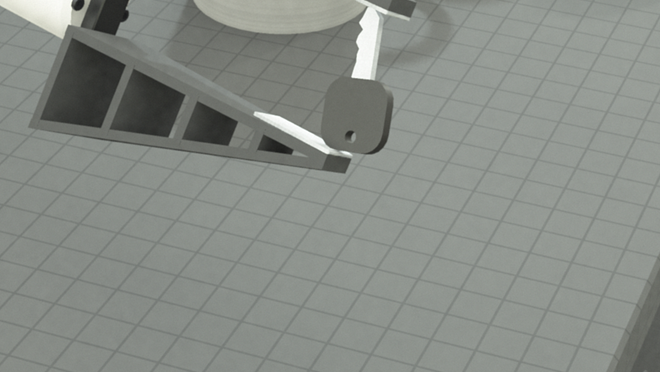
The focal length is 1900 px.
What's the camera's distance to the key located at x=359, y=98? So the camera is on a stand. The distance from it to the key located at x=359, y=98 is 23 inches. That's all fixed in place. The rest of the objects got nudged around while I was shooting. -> 23 inches
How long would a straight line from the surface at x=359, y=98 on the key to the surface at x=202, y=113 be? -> about 2.2 inches
